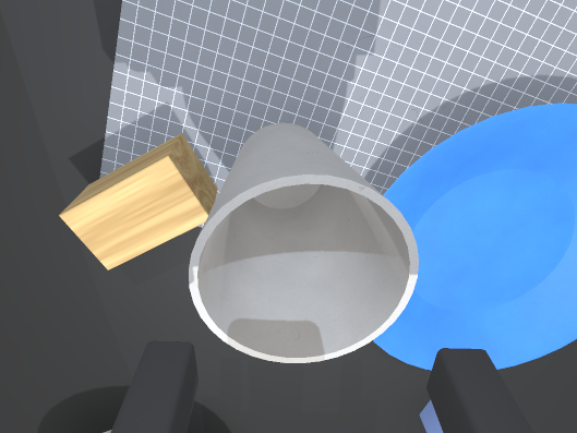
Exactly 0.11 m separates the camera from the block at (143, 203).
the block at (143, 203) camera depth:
0.11 m
